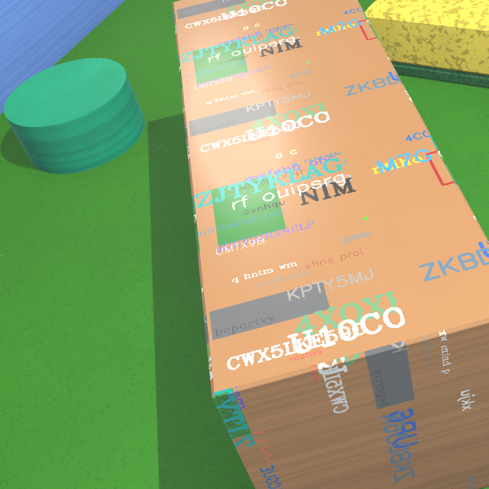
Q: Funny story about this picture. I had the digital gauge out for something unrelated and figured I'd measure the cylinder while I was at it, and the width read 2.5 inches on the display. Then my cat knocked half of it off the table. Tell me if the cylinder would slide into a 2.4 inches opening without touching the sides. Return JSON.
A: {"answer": false}
